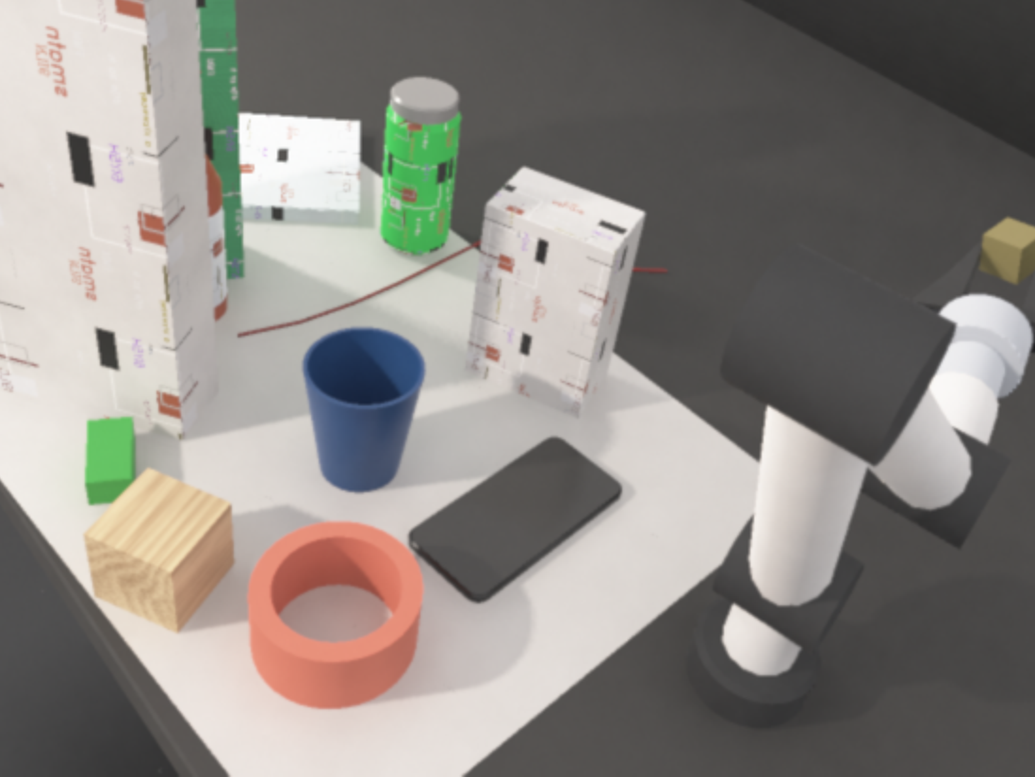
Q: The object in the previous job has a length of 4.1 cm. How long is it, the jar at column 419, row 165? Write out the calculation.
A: Distance from the camera ≈ 95.9 cm
Edge pixels: (414, 254), (426, 77)
Apparent size = sqrt((426 - 414)^2 + (254 - 77)^2) = 177 px
Focal length ≈ 1120 px
True size = distance from the camera * apparent size / focal length = 95.9 * 177 / 1120 = 15.2 cm
